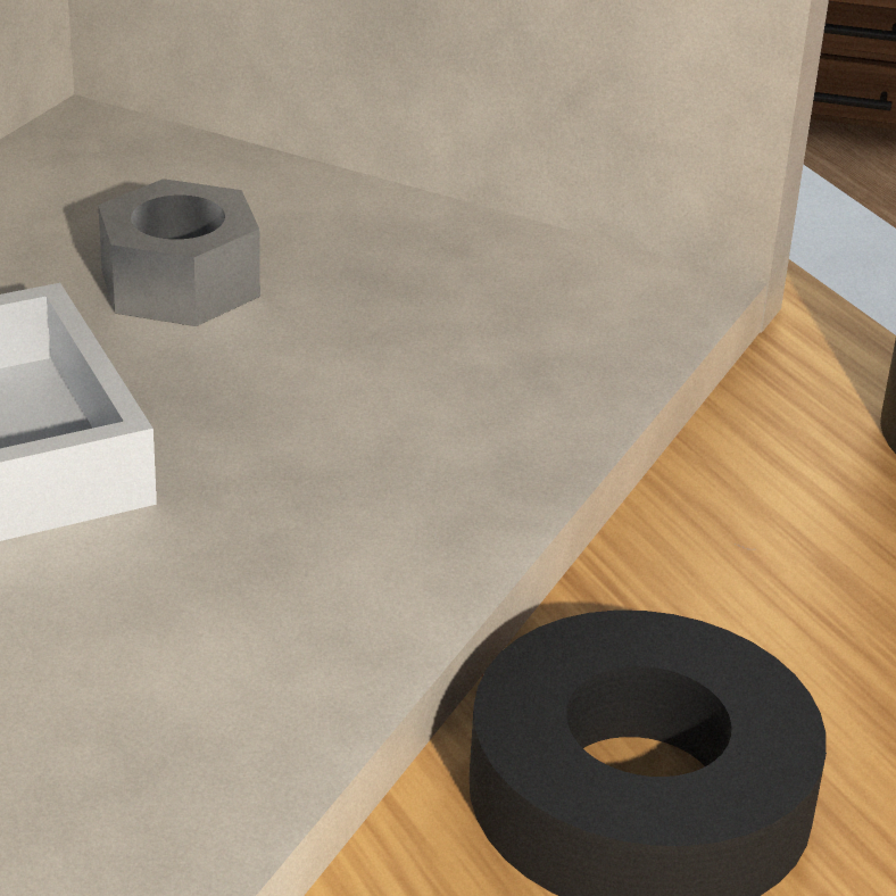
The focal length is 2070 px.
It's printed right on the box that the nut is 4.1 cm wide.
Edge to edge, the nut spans 4.1 cm.
